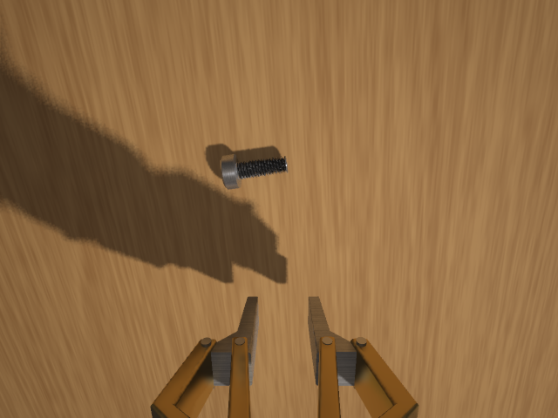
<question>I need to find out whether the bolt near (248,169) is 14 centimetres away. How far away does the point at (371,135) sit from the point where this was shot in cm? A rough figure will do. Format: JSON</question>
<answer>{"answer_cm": 17}</answer>
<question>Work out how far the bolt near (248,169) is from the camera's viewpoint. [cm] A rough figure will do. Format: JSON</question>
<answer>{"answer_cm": 17}</answer>
